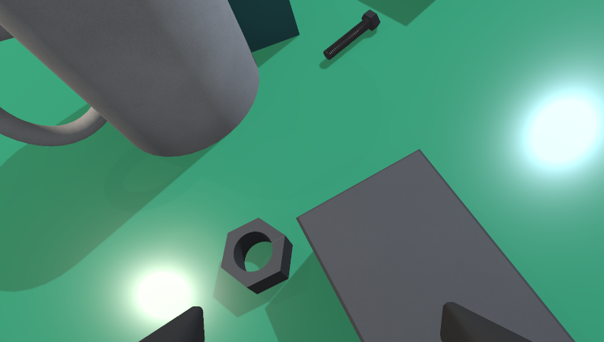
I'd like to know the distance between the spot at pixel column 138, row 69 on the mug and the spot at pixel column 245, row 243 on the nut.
8.4 cm.
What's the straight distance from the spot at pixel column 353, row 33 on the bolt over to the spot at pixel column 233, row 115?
7.9 cm.
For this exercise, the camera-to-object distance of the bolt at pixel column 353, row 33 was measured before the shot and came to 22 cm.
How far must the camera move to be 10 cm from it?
12 cm.
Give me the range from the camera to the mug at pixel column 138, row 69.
16.2 cm.
